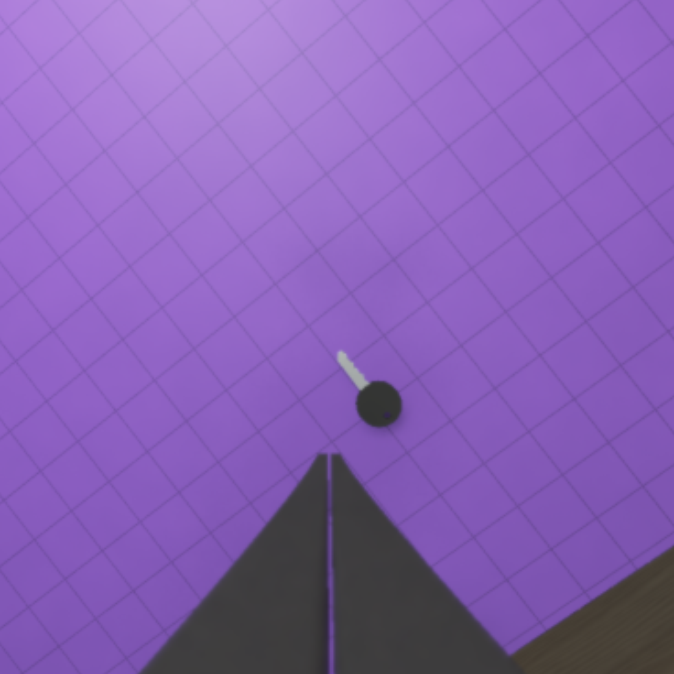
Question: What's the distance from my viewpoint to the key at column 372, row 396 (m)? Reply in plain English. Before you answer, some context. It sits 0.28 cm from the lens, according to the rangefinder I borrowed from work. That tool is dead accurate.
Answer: Roughly 0.28 m. The 0.28 cm figure must have the wrong number or unit.

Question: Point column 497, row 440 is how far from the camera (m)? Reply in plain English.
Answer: Depth: 0.29 m.

